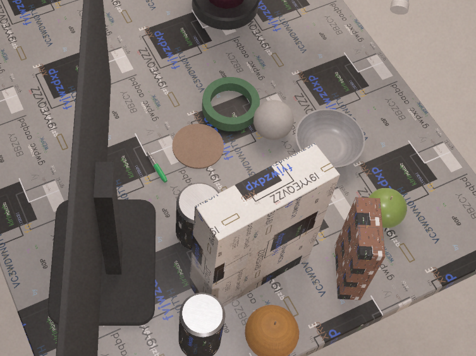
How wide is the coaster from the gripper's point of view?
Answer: Looks like 92 mm.
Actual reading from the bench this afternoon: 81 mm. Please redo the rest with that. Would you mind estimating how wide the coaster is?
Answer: I'll go with the given 81 mm.
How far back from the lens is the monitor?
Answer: 971 mm.
